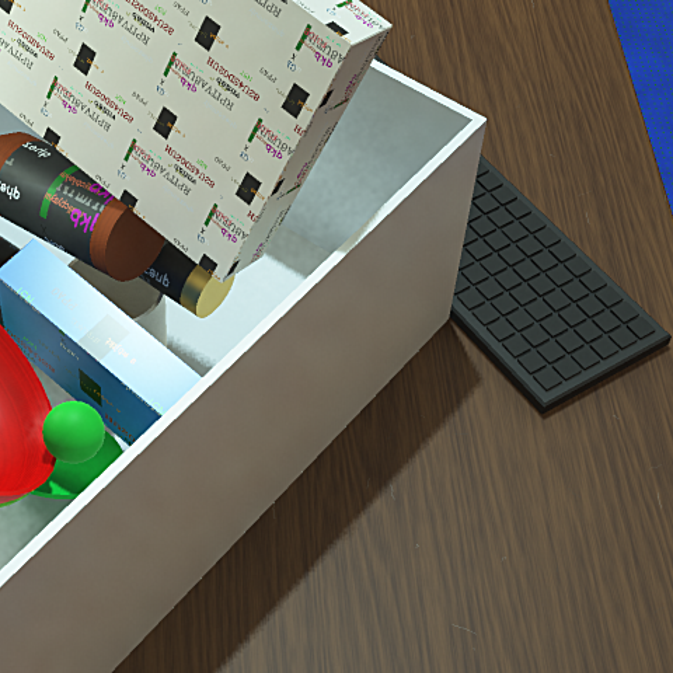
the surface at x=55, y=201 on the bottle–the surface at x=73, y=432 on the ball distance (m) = 0.207
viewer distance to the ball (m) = 0.969
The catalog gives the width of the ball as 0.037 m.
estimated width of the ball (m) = 0.037
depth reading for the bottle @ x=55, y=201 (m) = 1.103
